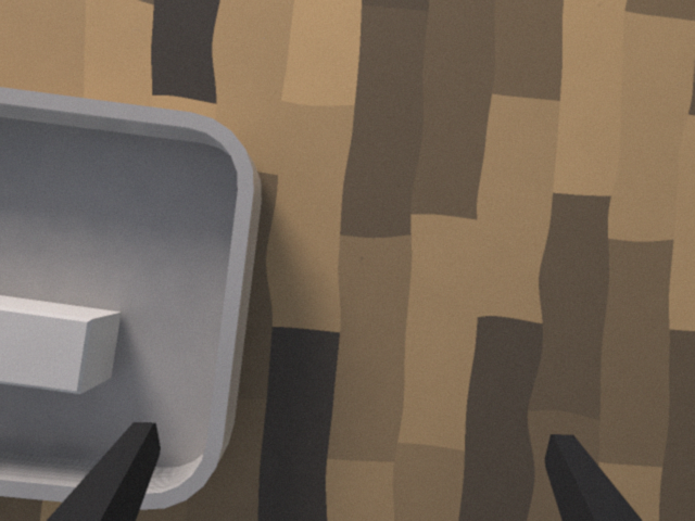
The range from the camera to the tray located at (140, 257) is 25 centimeters.
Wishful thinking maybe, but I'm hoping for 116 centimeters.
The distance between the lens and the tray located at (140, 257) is 25 centimeters.
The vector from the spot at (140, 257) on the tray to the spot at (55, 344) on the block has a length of 5 centimeters.
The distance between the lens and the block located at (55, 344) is 22 centimeters.
